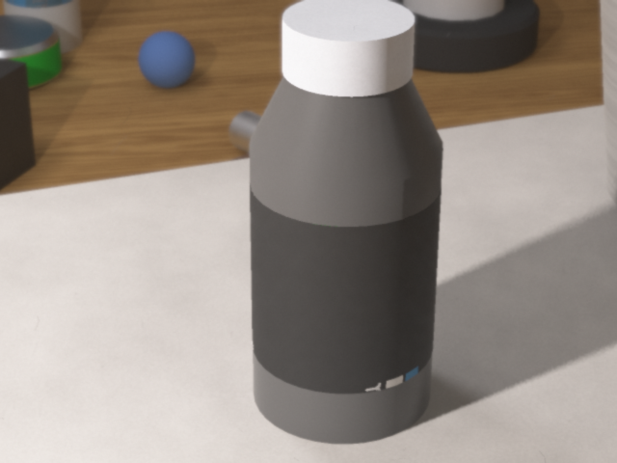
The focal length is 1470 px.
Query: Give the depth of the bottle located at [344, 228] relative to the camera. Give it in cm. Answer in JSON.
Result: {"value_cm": 33.3}
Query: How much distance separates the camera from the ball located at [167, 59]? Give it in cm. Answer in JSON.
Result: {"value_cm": 109.7}
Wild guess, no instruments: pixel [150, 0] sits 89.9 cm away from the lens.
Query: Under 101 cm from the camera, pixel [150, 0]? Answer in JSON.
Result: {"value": false}
